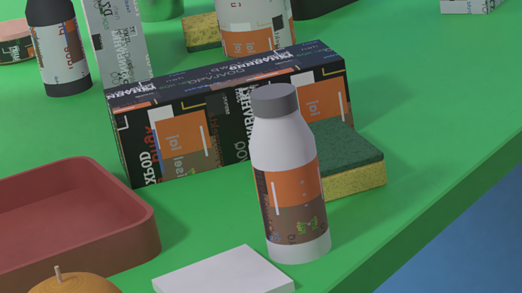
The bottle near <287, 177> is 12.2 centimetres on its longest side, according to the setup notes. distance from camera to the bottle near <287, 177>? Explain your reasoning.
Physical size = 12.2 cm (given)
Opposite edges: (271, 84), (302, 263)
Apparent size = sqrt((302 - 271)^2 + (263 - 84)^2) = 182 px
Focal length ≈ 1090 px
Depth = focal length * physical size / apparent size = 1090 * 12.2 / 182 = 73.1 cm
